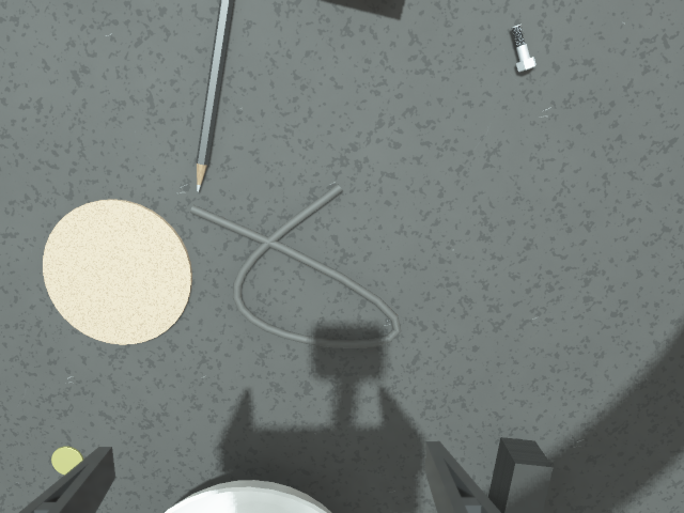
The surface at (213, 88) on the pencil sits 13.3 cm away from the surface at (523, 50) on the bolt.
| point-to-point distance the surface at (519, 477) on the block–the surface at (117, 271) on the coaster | 21.7 cm |
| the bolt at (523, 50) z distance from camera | 22.5 cm |
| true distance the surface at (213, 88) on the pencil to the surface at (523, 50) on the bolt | 13.3 cm |
